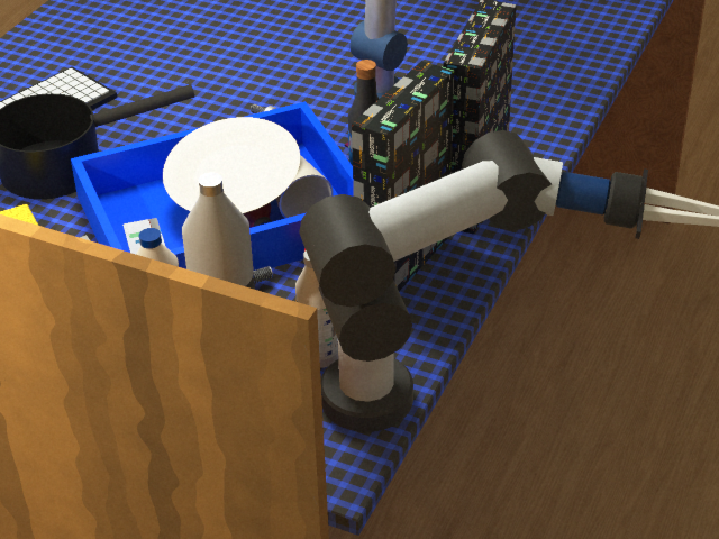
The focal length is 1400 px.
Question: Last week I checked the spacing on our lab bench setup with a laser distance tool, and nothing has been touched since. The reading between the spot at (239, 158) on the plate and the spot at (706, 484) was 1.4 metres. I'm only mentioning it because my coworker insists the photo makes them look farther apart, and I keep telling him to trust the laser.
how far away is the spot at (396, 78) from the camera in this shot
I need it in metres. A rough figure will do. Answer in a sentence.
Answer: The spot at (396, 78) sits 2.8 metres from the camera.

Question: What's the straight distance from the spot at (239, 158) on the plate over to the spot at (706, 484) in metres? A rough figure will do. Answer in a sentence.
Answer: Measured in 3D, the distance from the spot at (239, 158) on the plate to the spot at (706, 484) is 1.4 metres.

